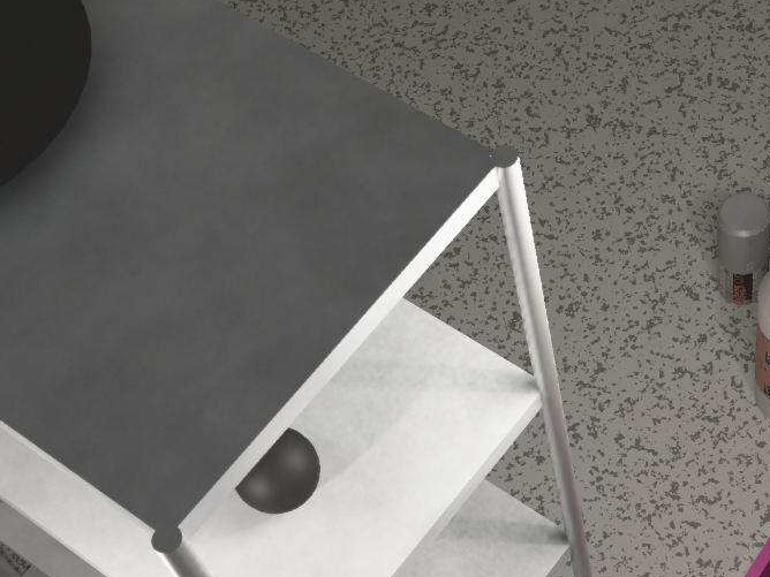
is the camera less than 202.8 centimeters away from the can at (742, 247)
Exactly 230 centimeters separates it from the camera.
no
